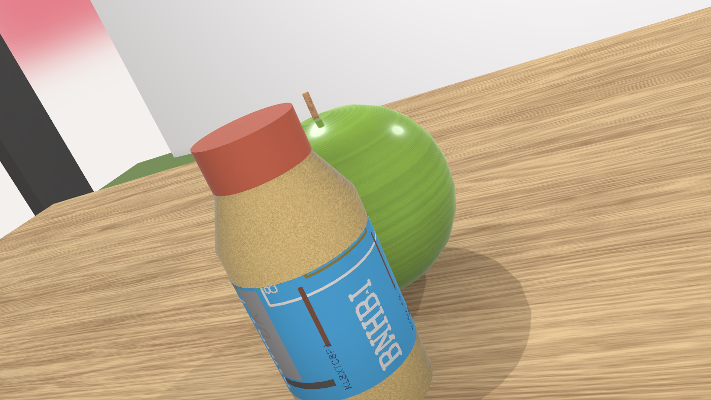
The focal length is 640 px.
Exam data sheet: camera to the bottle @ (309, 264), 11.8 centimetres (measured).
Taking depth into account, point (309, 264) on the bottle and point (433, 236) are 5.3 centimetres apart.
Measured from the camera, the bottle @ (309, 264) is 11.8 centimetres away.
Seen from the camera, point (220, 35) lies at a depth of 359.6 centimetres.
